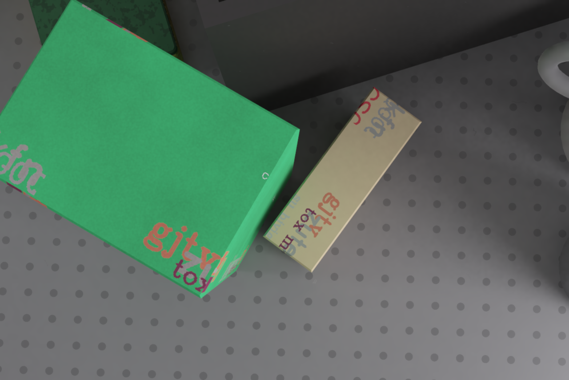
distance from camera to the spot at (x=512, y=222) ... 379mm
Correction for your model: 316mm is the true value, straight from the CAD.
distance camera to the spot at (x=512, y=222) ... 316mm
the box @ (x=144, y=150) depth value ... 178mm
